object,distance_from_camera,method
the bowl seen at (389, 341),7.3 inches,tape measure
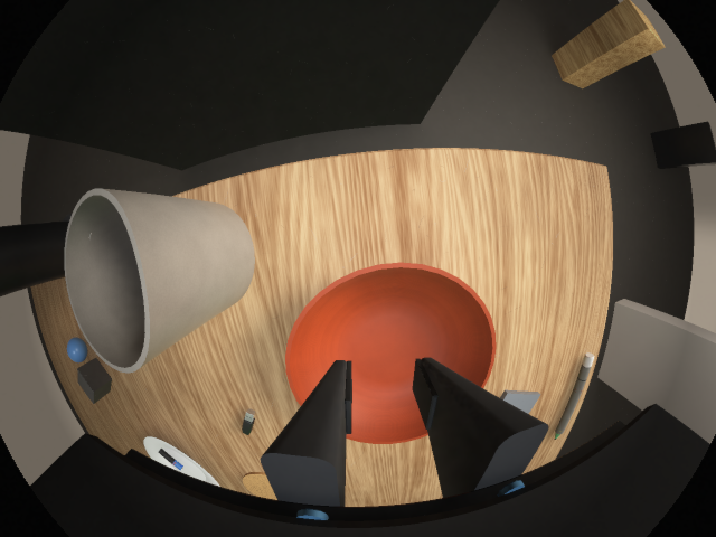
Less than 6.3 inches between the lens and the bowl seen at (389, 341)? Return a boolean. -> False
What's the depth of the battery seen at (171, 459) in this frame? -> Around 8.4 inches.
